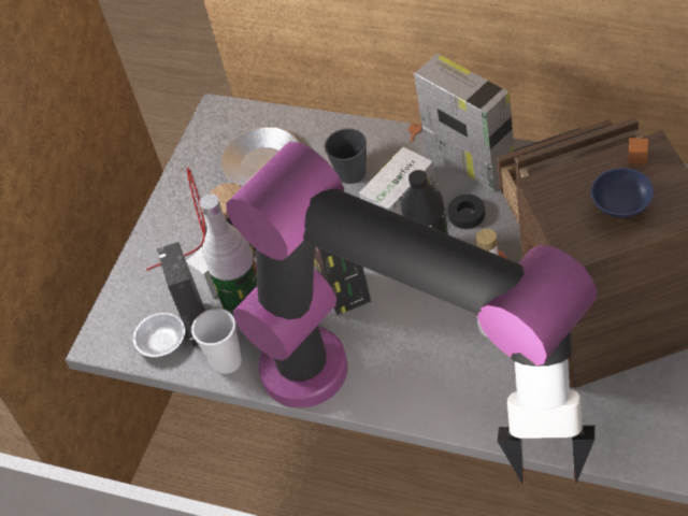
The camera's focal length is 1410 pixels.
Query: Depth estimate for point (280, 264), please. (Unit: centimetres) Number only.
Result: 195
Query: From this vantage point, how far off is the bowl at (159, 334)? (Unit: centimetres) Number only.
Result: 239
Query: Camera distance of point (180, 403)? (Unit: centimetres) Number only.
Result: 323
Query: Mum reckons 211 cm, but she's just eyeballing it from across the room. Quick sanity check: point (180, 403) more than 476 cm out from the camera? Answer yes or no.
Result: No
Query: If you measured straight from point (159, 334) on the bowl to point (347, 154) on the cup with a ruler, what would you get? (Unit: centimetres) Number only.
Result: 48
